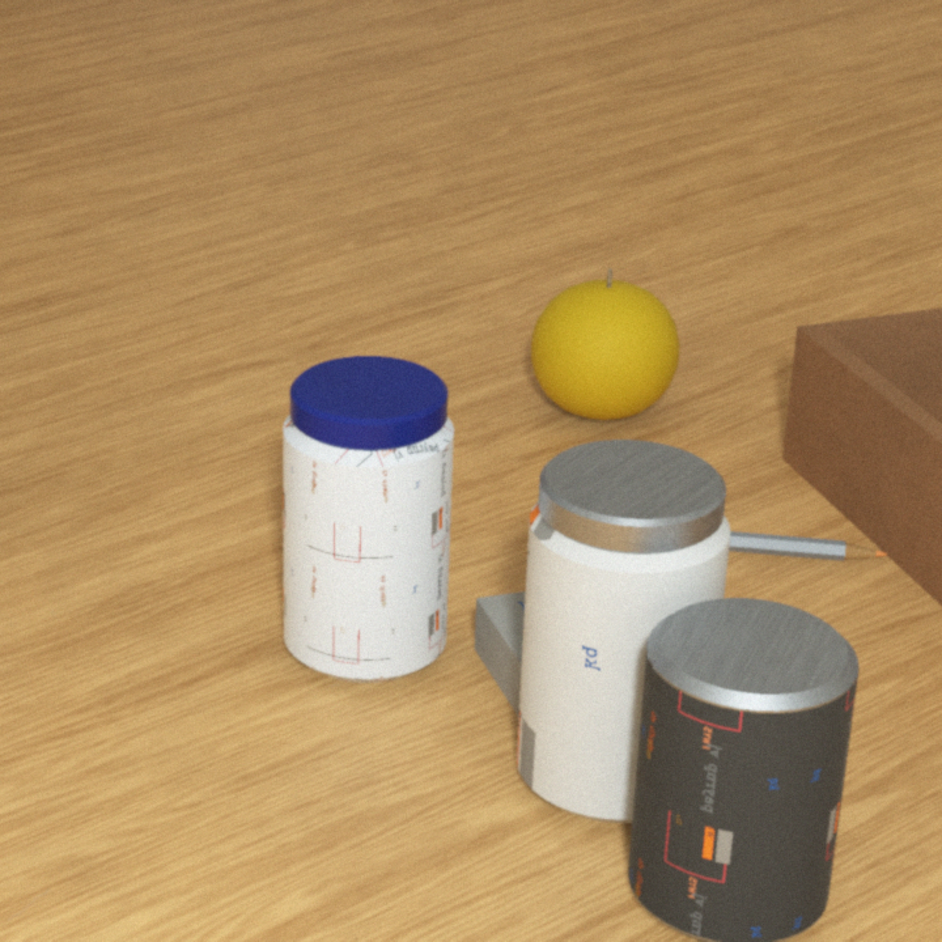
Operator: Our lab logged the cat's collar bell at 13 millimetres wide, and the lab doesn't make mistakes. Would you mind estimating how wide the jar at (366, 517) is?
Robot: I'd say 70 millimetres.
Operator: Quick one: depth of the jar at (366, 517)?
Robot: 958 millimetres from the camera.
